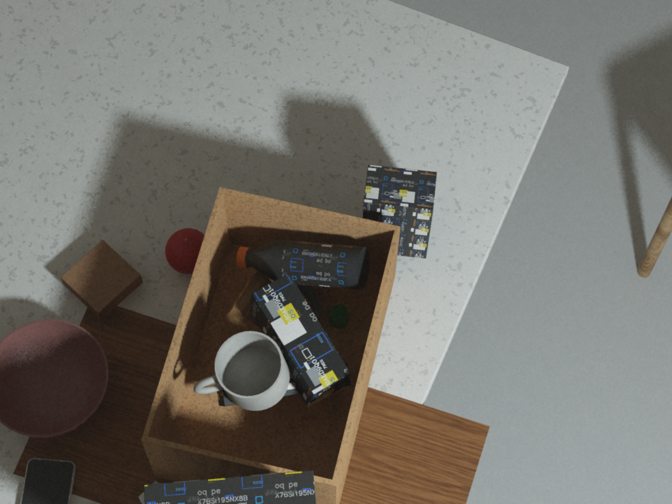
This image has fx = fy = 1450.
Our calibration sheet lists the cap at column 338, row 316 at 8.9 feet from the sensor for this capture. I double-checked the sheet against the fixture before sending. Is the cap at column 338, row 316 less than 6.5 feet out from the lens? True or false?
False
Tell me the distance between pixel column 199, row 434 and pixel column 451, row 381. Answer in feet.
Approximately 4 feet
